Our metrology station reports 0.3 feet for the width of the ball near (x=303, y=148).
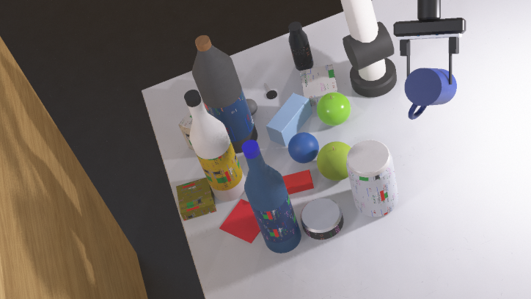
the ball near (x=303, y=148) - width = 0.3 feet
